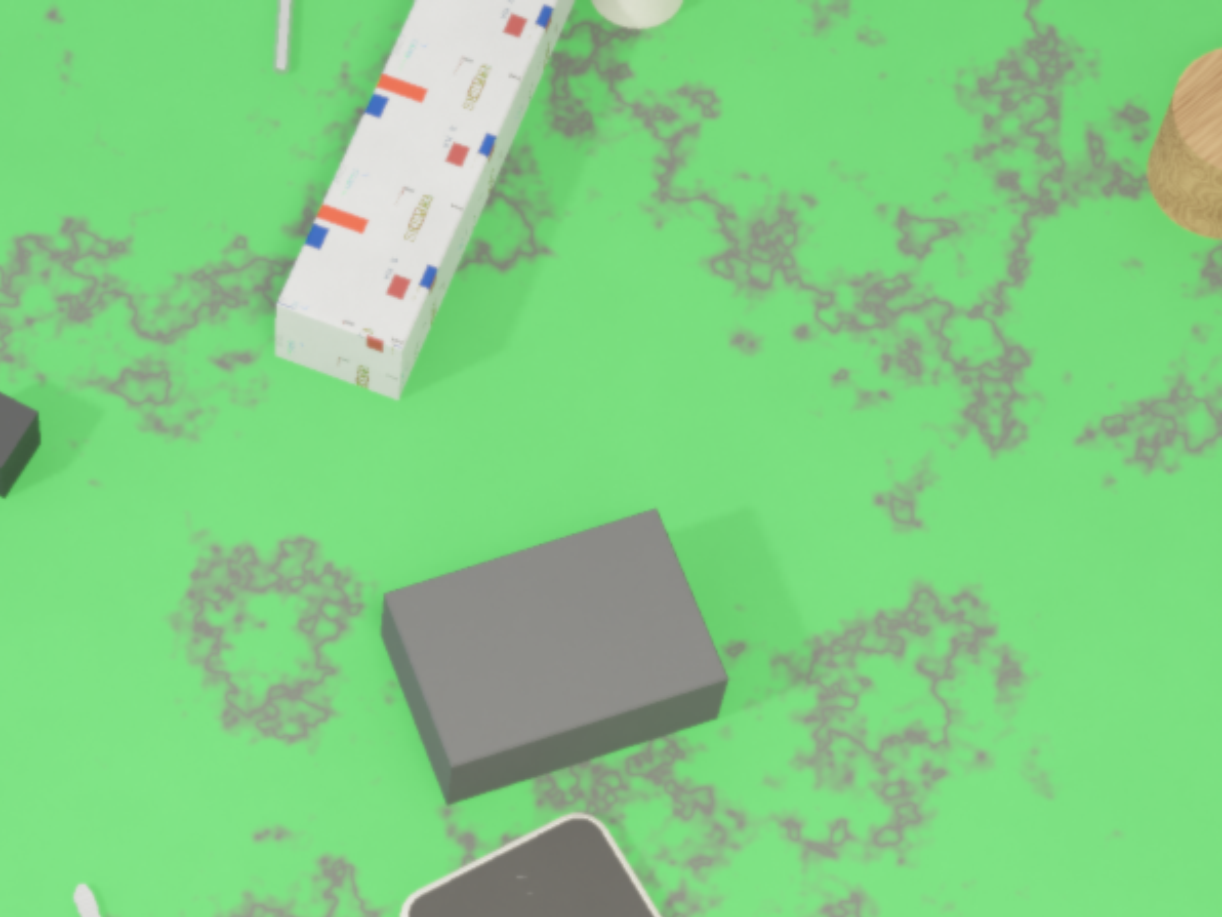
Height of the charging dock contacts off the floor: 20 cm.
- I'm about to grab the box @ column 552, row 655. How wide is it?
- 10 cm
